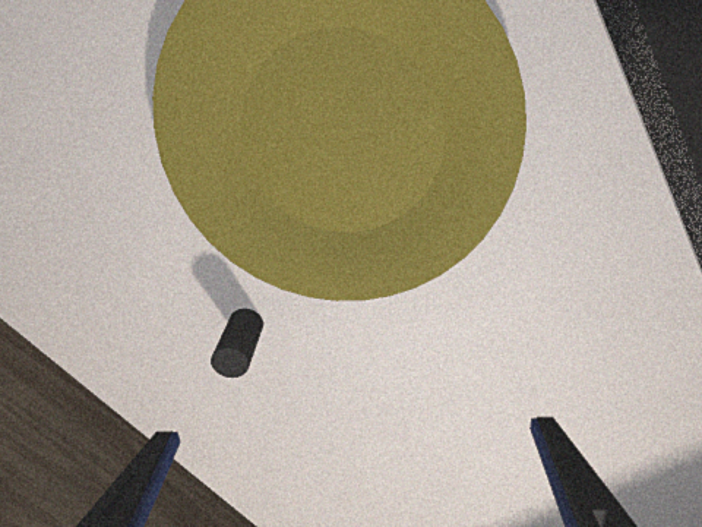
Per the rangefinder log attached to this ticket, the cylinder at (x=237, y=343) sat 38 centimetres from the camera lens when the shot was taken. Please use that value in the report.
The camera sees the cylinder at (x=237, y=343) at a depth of 38 centimetres.
